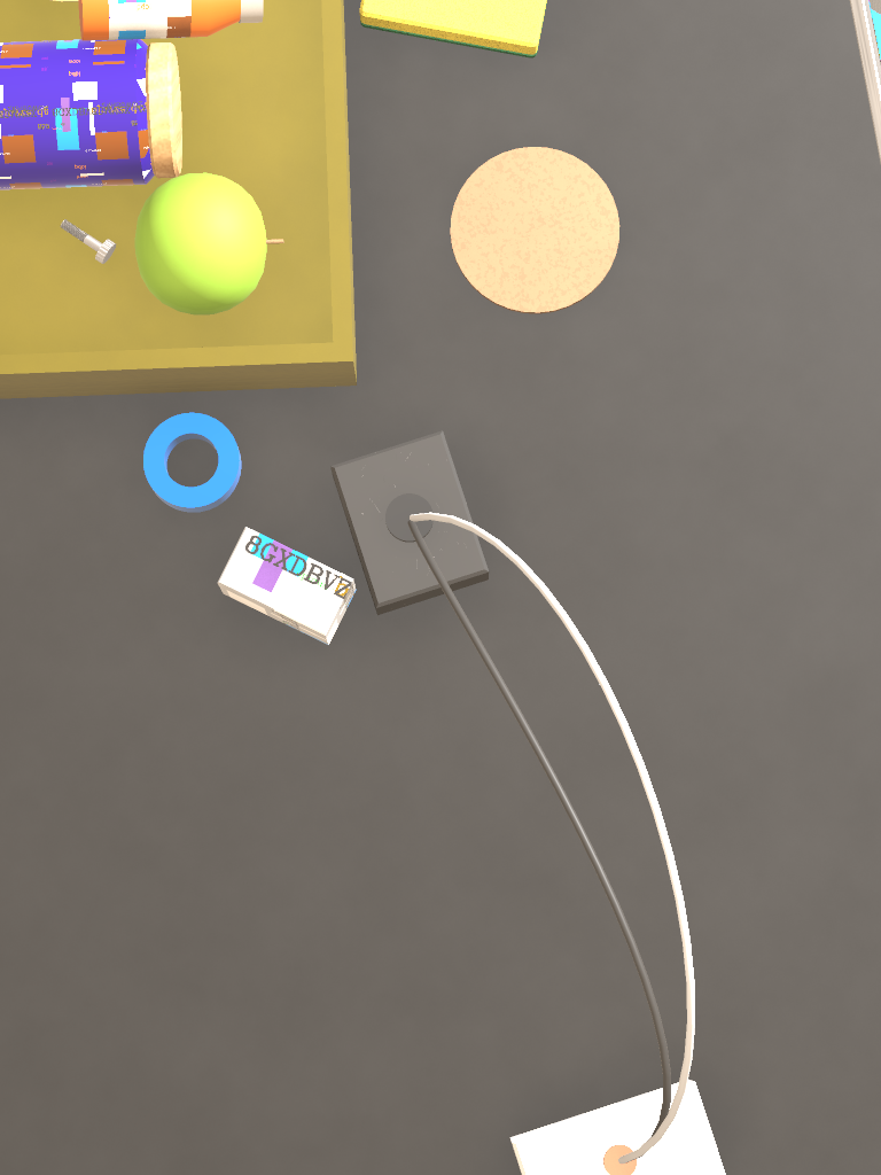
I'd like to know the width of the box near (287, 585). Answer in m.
approximately 0.04 m
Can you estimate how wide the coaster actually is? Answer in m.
approximately 0.1 m
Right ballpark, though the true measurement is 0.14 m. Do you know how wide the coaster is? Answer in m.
0.14 m
